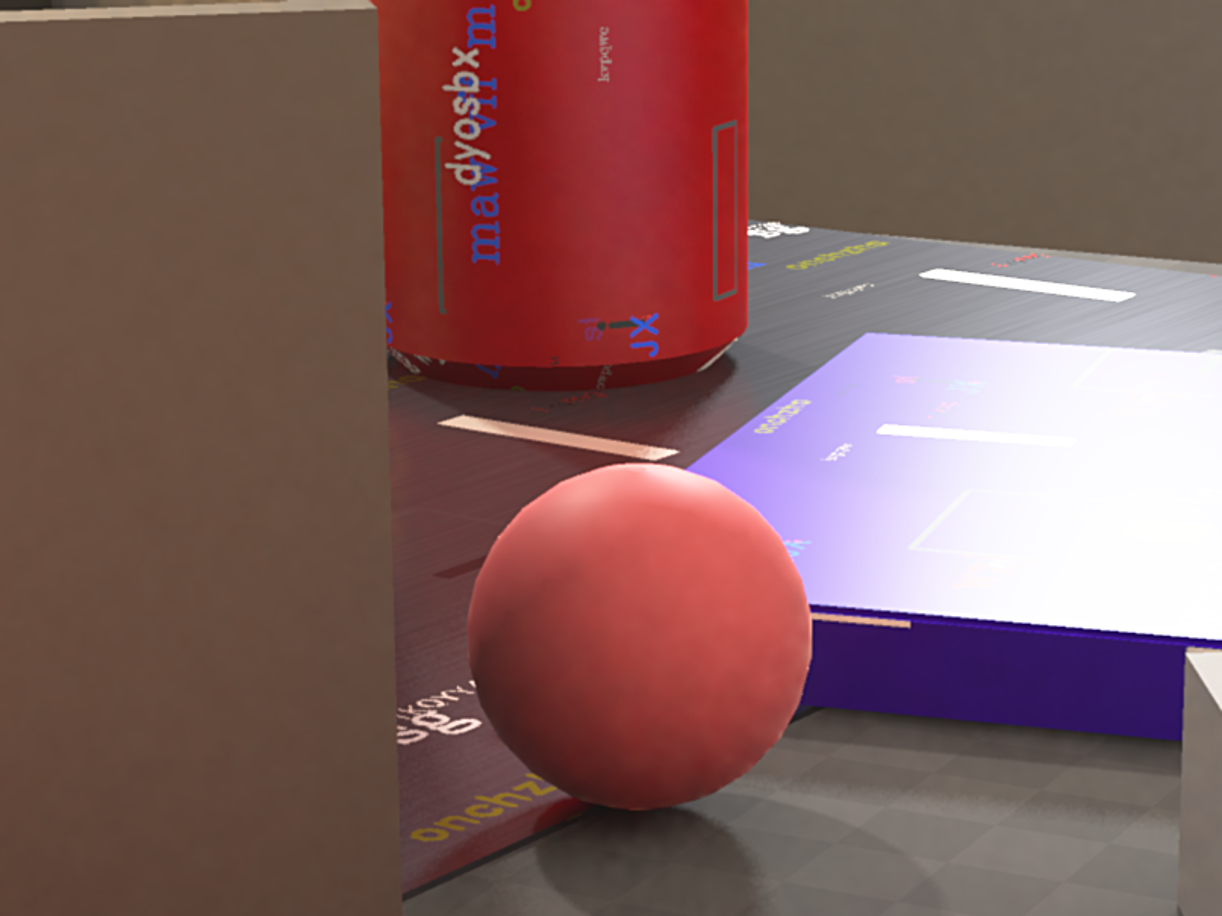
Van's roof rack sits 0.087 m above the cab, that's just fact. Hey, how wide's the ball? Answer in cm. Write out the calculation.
Distance from the camera ≈ 45.1 cm
Endpoints: (517, 515), (760, 758)
Apparent size = √((760 − 517)² + (758 − 515)²) = 344 px
Focal length ≈ 3700 px
Actual size = distance from the camera × apparent size / focal length = 45.1 × 344 / 3700 = 4.2 cm
